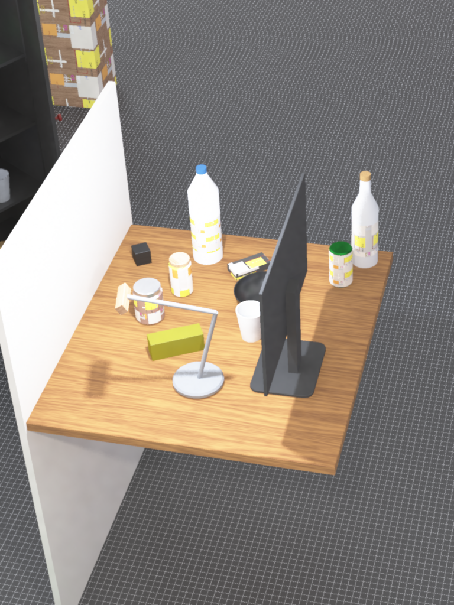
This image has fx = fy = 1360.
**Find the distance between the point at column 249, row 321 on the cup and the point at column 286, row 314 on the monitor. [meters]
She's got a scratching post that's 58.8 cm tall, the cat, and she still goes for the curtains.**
Around 0.21 m.

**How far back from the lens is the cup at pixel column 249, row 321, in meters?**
Around 3.65 m.

